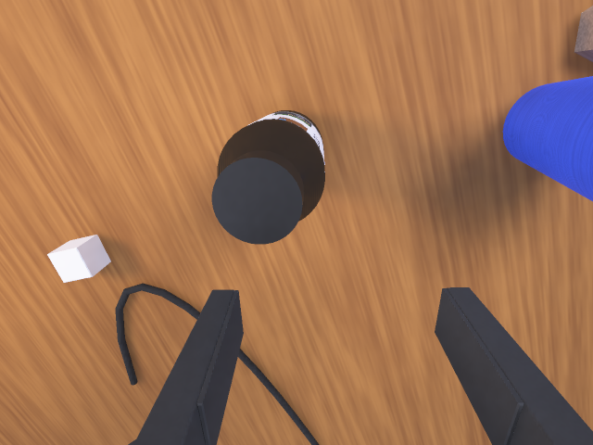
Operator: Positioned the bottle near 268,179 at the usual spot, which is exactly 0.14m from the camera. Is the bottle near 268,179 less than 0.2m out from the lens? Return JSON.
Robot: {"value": true}
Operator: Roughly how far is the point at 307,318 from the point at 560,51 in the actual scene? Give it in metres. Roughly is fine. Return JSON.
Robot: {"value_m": 0.31}
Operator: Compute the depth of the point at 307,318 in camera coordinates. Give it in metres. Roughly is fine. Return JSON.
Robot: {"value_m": 0.34}
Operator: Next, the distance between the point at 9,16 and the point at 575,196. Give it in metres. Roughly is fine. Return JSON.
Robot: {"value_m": 0.48}
